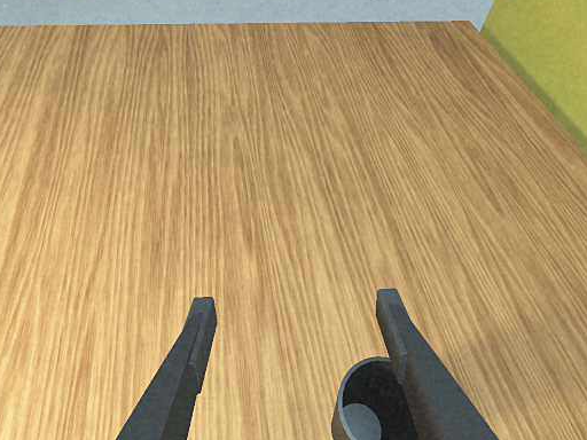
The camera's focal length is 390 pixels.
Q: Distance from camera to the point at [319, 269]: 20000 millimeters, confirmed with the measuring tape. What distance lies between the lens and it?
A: It looks closer to 440 millimeters, so I'd double-check that 20000 millimeters.
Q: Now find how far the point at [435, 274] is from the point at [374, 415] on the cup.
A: 176 millimeters
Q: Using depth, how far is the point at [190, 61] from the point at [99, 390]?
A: 535 millimeters
